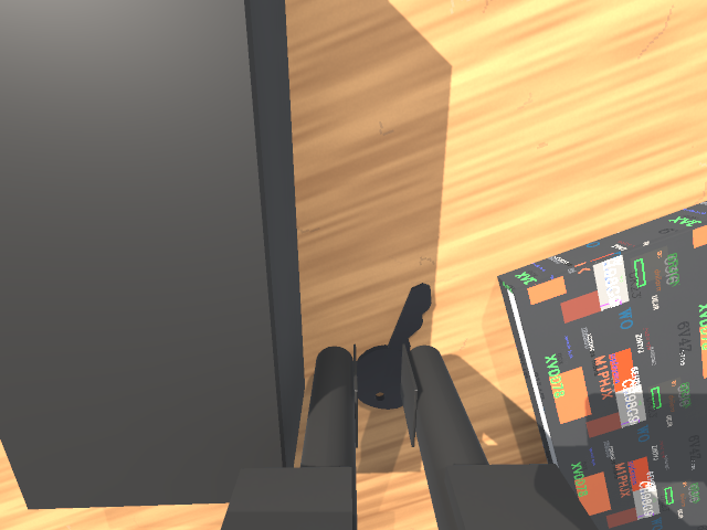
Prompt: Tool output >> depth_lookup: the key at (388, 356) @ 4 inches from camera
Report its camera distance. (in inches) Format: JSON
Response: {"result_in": 4}

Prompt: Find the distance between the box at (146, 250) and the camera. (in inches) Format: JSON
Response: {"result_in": 2.1}

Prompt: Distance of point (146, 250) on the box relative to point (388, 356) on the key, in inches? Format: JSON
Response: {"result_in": 2.7}

